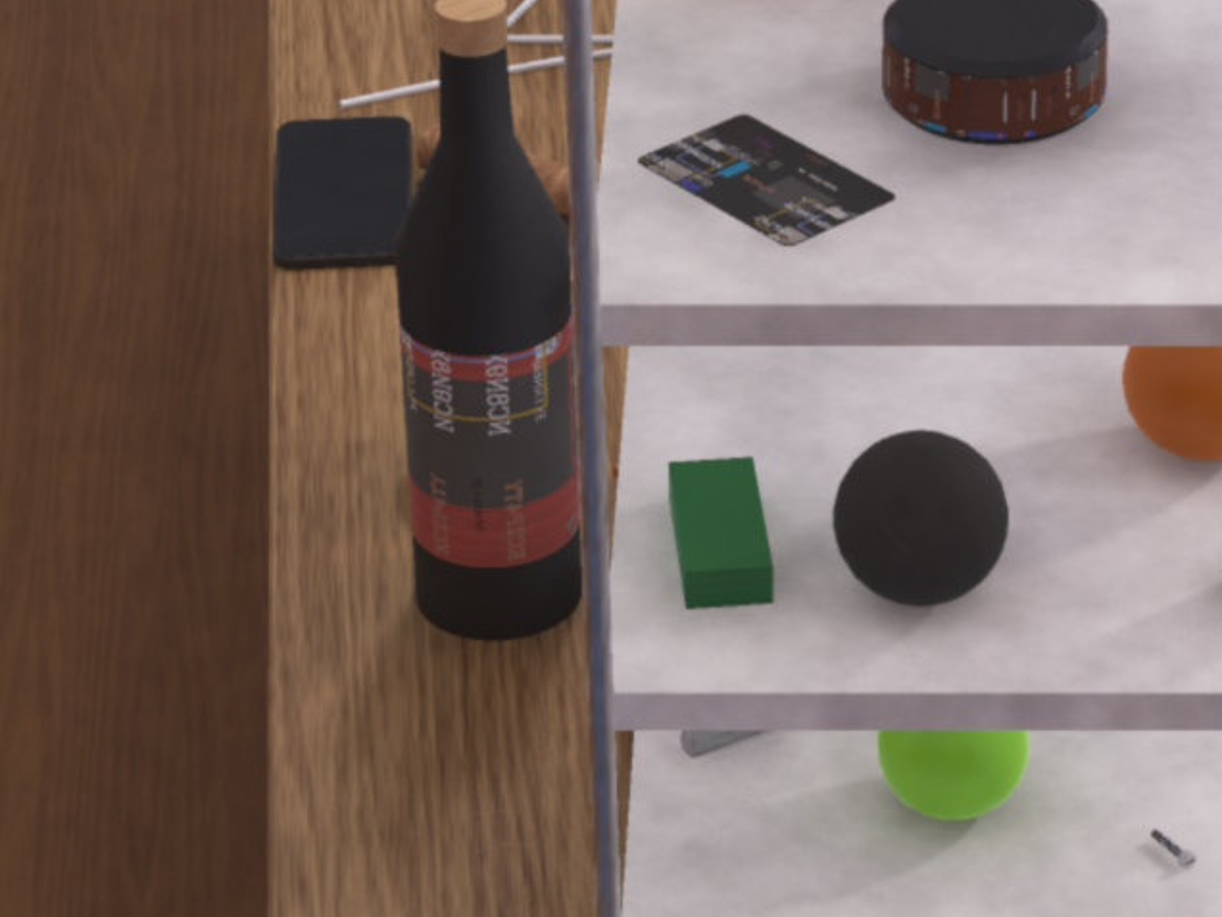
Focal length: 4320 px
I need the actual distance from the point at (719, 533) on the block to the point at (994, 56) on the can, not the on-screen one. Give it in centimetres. ~22 cm
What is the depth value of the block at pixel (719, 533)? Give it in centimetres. ~165 cm
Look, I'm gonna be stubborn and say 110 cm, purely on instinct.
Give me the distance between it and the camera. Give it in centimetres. ~165 cm
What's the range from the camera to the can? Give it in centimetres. ~159 cm
